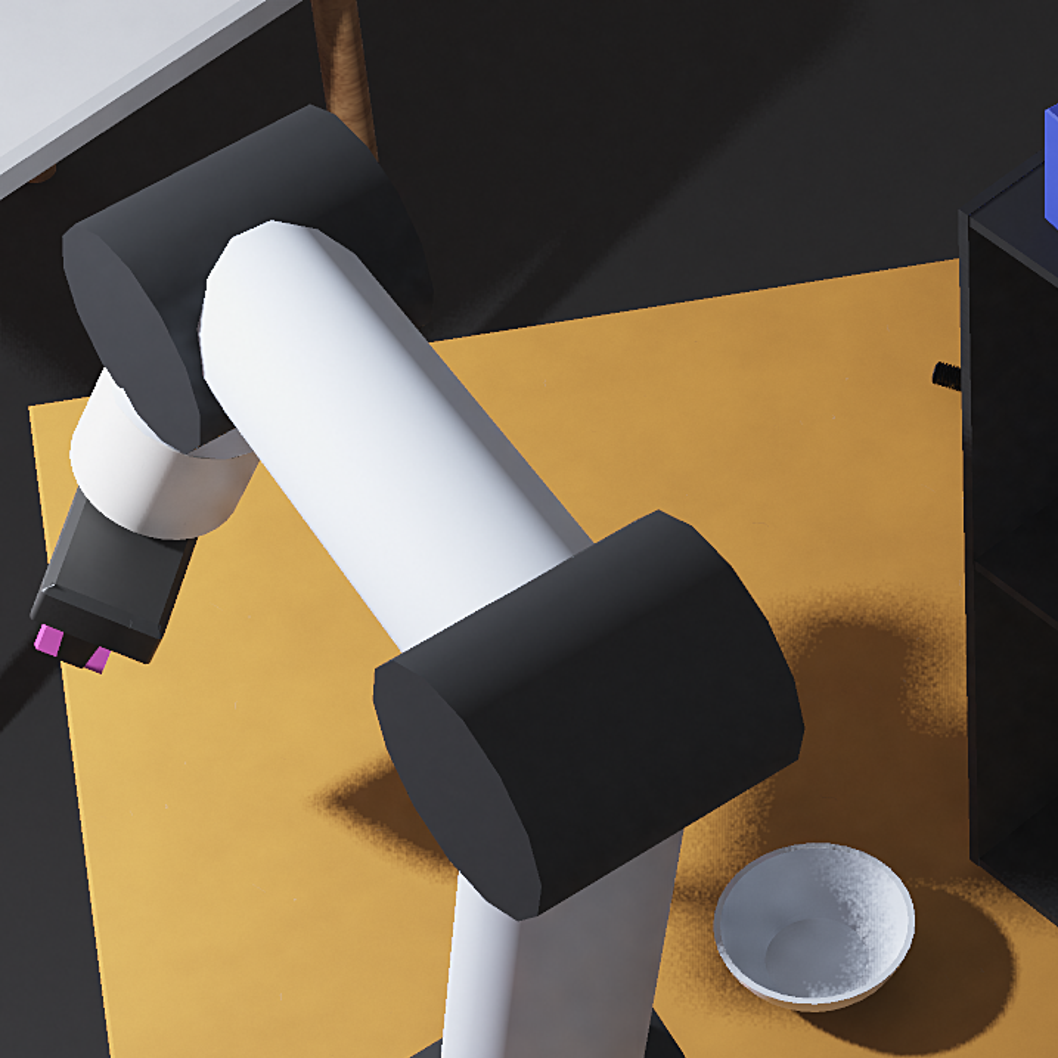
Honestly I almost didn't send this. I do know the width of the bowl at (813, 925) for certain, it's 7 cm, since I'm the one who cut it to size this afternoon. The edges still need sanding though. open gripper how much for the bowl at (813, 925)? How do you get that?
Physical size = 7.0 cm, as given
So the width is 7.0 cm.
